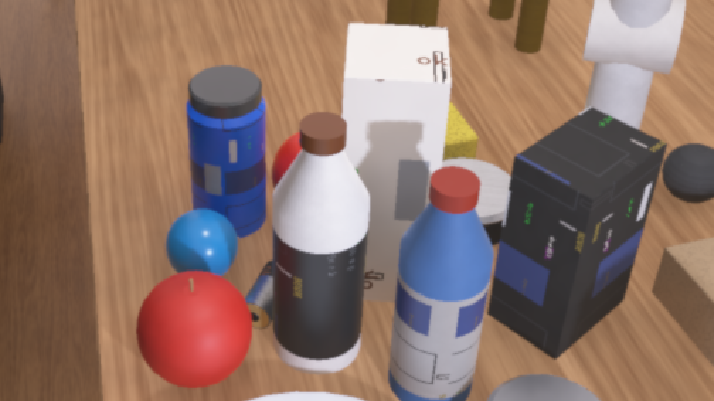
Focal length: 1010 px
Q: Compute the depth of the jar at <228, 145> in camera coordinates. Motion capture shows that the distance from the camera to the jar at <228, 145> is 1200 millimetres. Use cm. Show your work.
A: Distance from the camera ~ 120.0 cm (from the question)
No estimate is needed, so the answer is 120.0 cm.
